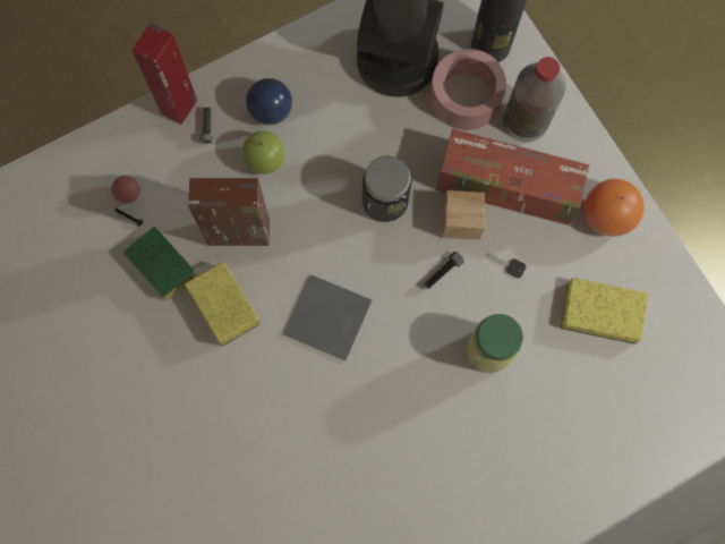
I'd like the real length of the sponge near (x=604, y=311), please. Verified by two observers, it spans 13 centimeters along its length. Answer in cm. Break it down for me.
Real span = 13.0 cm (from the question)
Answer: 13.0 cm
